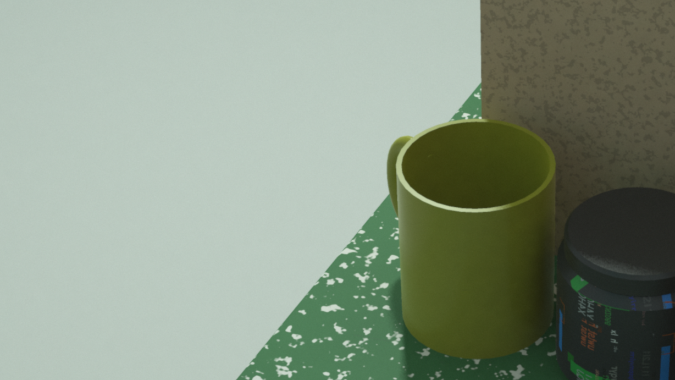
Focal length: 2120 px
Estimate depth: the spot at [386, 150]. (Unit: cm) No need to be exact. Approximately 264cm.
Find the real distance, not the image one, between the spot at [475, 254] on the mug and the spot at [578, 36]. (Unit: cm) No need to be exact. Estimated: 14cm.
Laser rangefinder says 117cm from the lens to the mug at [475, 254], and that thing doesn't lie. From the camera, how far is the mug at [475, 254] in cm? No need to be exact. It's 117cm away.
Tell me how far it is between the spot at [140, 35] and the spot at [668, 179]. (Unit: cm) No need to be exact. It comes to 173cm.
